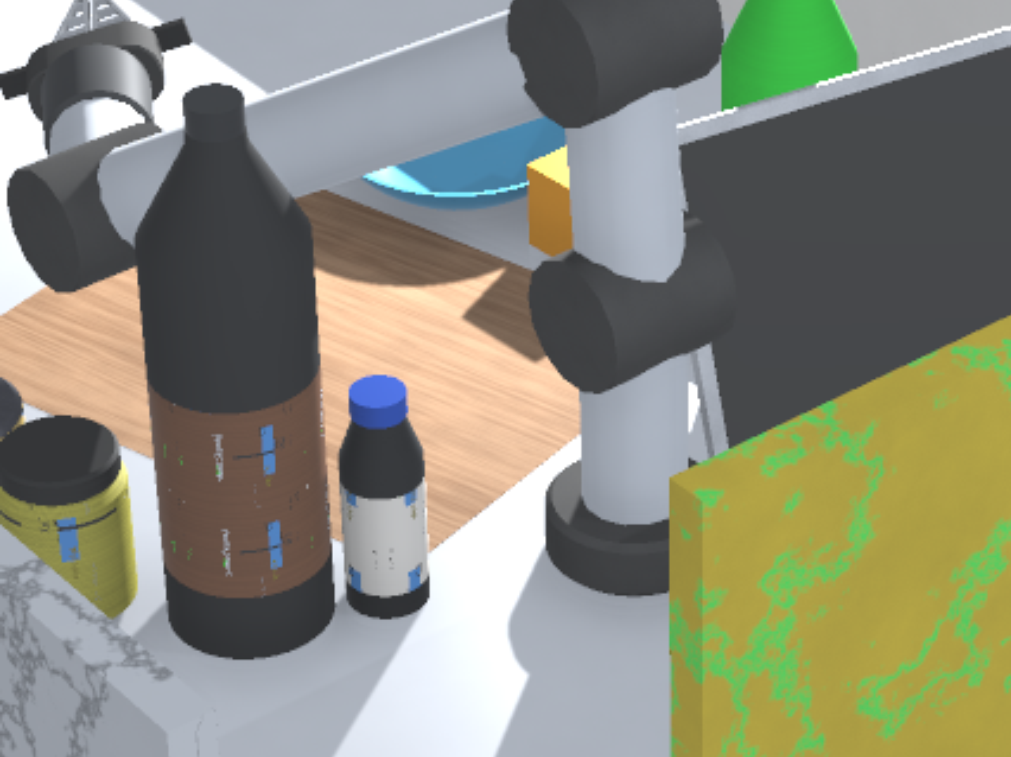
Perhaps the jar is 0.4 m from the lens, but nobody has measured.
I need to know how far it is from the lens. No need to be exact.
2.1 m
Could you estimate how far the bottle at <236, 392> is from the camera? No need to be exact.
2.1 m
